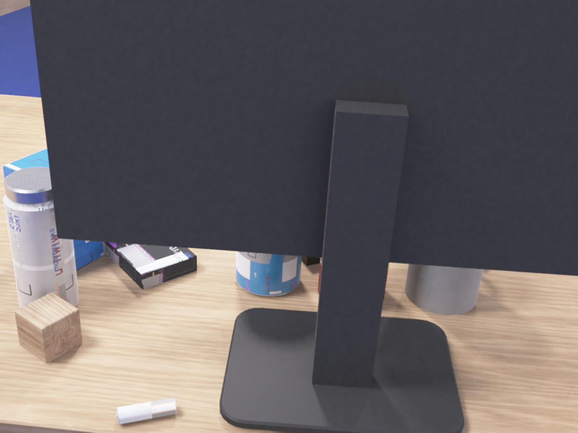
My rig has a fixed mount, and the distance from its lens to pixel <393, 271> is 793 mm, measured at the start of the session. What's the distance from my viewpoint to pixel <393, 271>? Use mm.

It's 793 mm.

